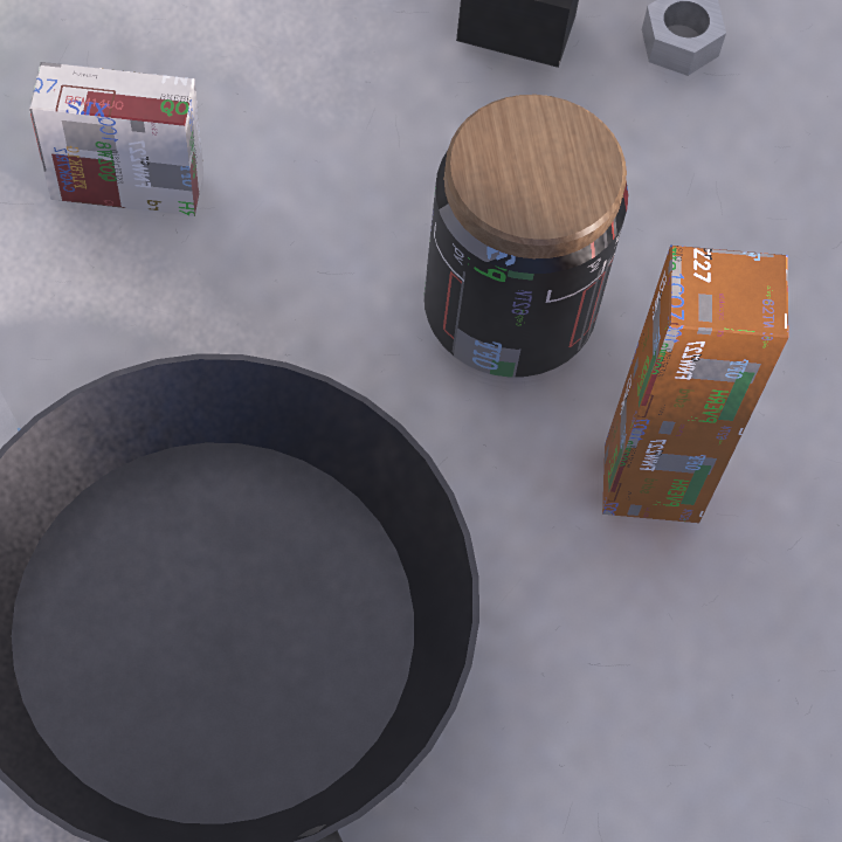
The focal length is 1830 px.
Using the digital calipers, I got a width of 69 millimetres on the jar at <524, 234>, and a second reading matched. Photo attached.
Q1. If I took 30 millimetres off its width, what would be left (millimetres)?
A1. That would be 39 millimetres.

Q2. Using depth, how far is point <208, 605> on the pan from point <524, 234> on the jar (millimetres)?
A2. It comes to 184 millimetres.

